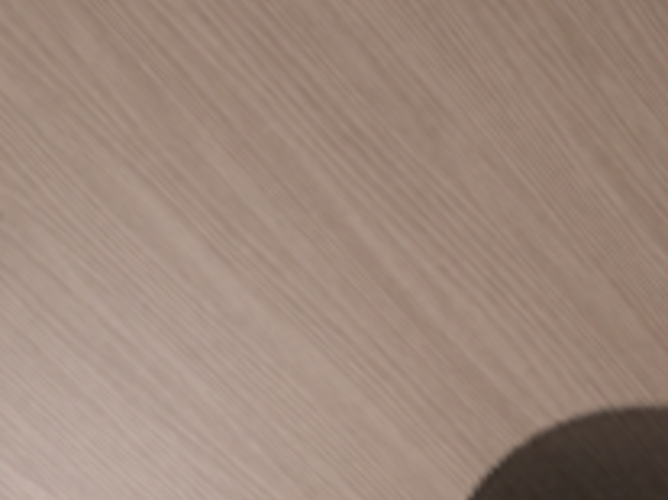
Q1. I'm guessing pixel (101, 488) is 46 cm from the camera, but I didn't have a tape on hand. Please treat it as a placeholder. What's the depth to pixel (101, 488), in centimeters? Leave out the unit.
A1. 36.6

